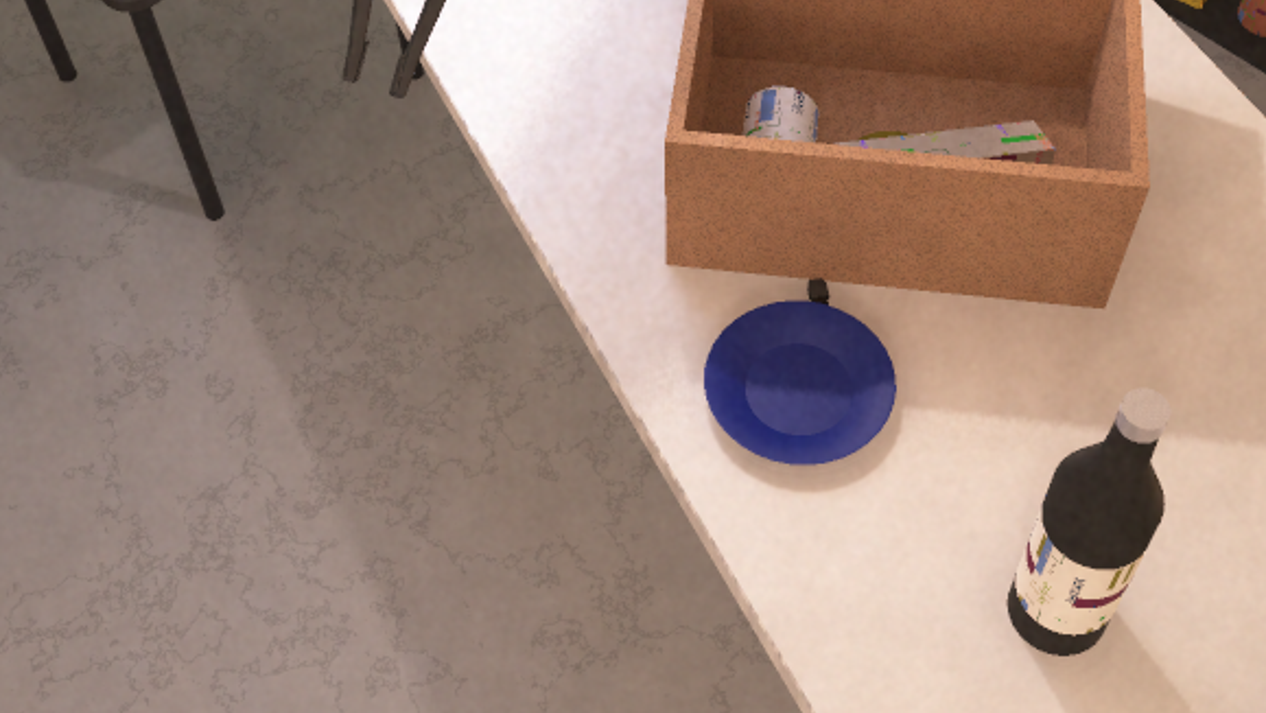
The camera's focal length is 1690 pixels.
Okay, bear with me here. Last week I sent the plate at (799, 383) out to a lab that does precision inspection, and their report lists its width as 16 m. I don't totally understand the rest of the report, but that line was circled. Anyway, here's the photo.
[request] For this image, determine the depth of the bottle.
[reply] roughly 111.6 centimetres
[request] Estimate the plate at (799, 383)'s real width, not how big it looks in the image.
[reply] That 16 m doesn't fit this picture. I'd estimate 15.7 centimetres.
